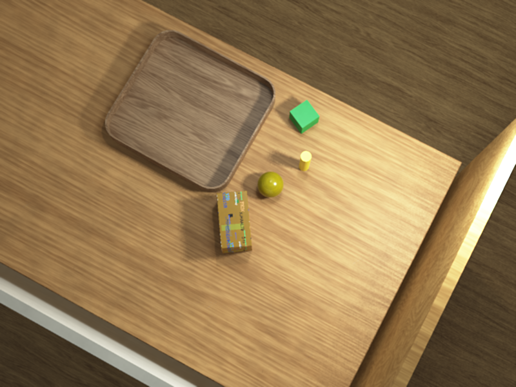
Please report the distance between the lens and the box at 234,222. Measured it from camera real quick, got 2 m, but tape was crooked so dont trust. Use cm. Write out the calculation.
Actual size ≈ 6.2 cm
Opposite edges: (219, 223), (249, 220)
Size in the image = √((249 - 219)² + (223 - 220)²) = 30 px
Focal length ≈ 820 px
Depth = focal length · actual size / size in the image = 820 · 6.2 / 30 = 169.5 cm
